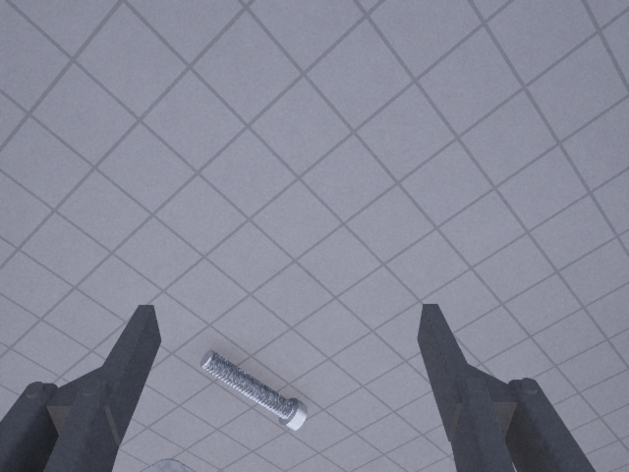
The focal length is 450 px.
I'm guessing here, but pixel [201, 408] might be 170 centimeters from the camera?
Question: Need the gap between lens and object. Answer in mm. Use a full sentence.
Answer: Along the camera's viewing axis, pixel [201, 408] is 306 mm out.

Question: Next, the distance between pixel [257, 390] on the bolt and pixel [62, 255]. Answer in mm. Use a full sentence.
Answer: Going straight from pixel [257, 390] on the bolt to pixel [62, 255] covers 136 mm.

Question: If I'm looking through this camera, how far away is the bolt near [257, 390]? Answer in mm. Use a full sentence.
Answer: The bolt near [257, 390] has a depth from the camera of 279 mm.

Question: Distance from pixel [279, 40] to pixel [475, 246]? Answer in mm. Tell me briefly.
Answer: Straight-line distance, pixel [475, 246] to pixel [279, 40]: 143 mm.

